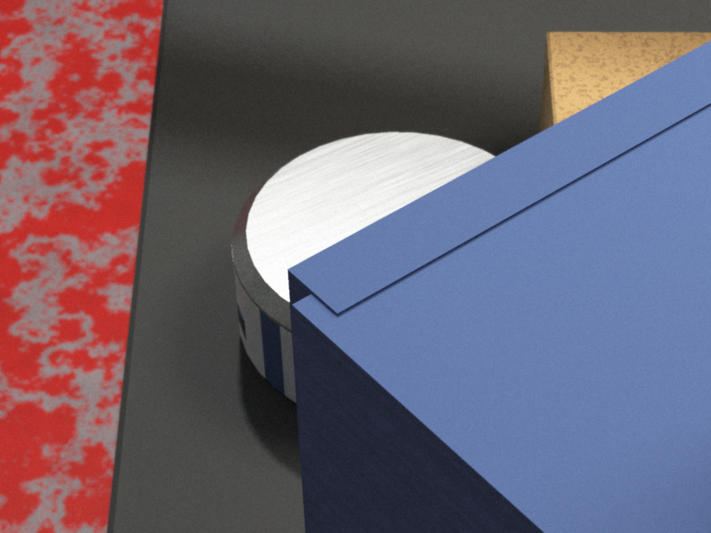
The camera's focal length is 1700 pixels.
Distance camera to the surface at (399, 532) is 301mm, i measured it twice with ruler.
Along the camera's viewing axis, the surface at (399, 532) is 301mm out.
